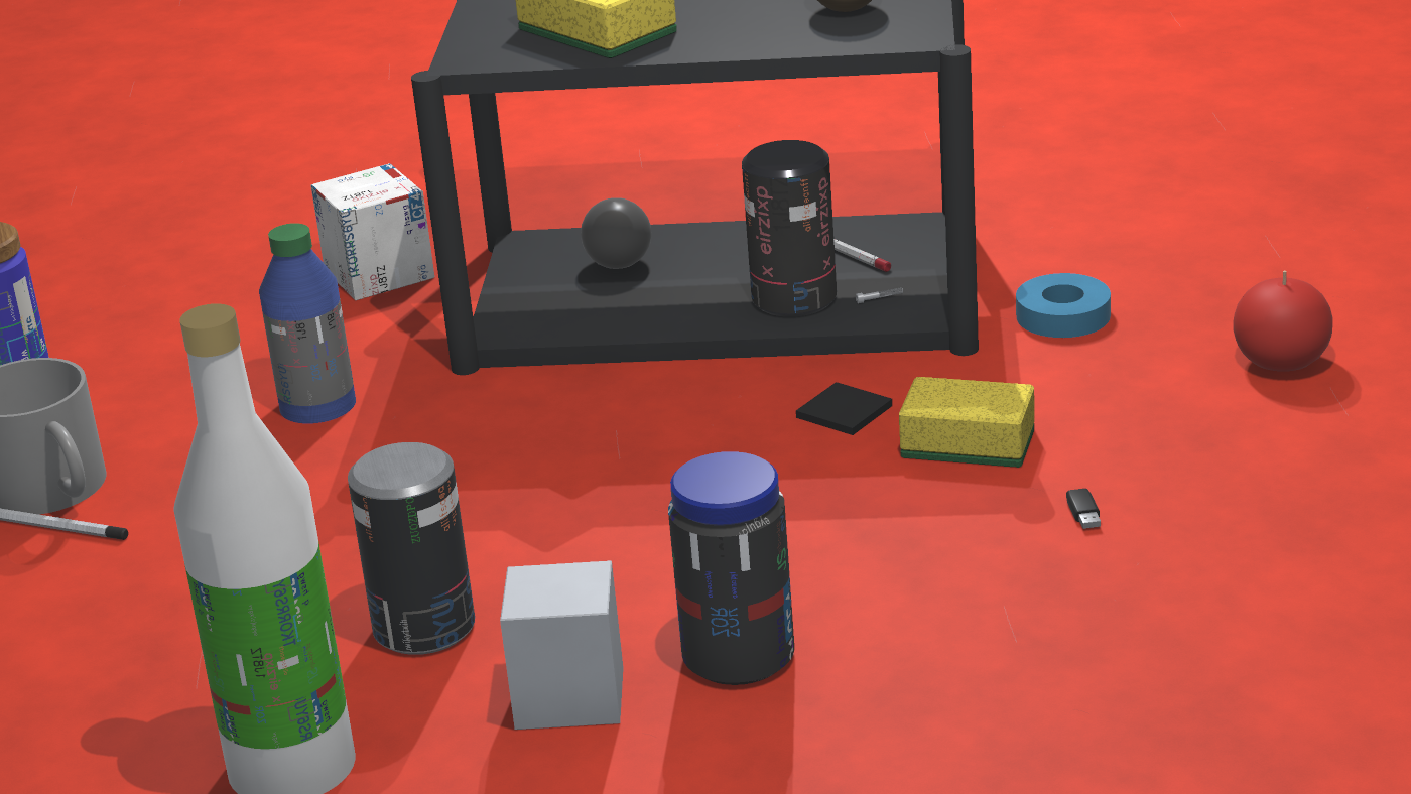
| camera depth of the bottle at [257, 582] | 143 centimeters |
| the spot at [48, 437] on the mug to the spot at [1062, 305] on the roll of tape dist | 75 centimeters |
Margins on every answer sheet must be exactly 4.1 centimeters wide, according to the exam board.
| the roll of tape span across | 7 centimeters |
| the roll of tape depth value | 194 centimeters |
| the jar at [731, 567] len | 14 centimeters |
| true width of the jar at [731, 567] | 7 centimeters |
